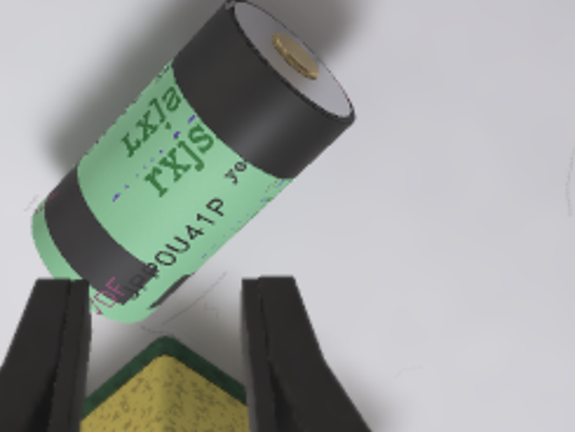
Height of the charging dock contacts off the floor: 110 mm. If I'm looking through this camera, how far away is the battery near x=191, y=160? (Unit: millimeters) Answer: 163 mm
